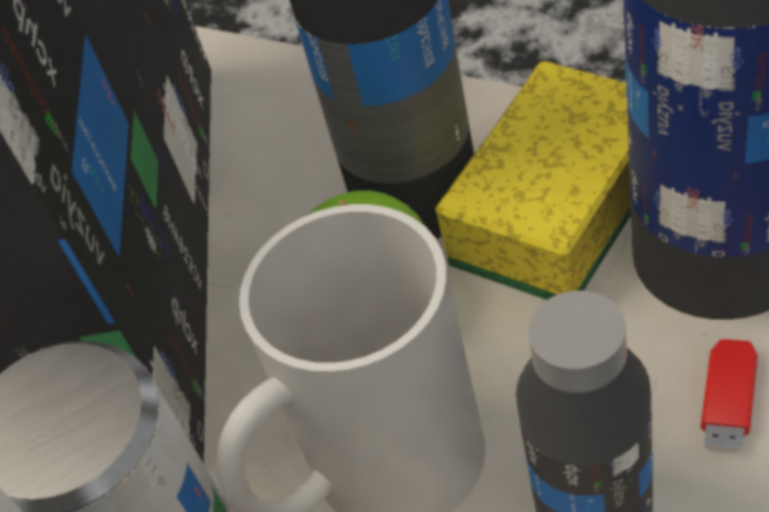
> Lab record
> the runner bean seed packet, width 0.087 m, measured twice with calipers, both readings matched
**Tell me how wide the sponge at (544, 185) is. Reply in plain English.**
Edge to edge, the sponge at (544, 185) spans 0.071 m.

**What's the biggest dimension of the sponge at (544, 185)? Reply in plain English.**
The overall length of the sponge at (544, 185) works out to 0.101 m.

